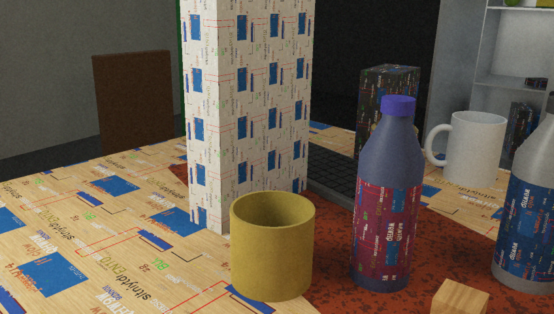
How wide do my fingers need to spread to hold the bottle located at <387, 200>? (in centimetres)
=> 5.8 cm.
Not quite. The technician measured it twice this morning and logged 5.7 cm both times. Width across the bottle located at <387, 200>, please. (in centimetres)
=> 5.7 cm.
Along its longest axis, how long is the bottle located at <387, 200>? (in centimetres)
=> 18.8 cm.
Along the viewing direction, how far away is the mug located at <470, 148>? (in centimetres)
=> 67.3 cm.
